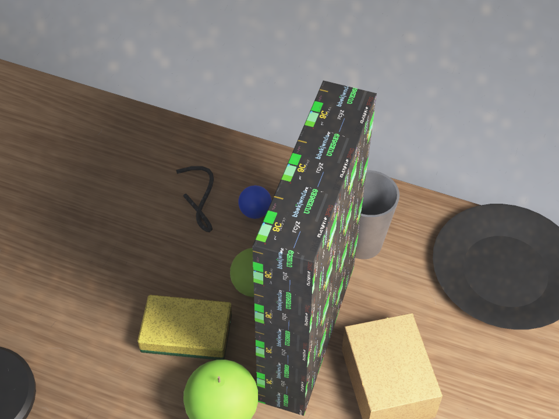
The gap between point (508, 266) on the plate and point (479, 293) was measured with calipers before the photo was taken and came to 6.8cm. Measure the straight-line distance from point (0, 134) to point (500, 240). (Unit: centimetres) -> 82.6cm
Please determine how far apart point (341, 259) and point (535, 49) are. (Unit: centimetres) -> 177.8cm
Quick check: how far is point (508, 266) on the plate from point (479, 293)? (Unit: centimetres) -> 6.8cm
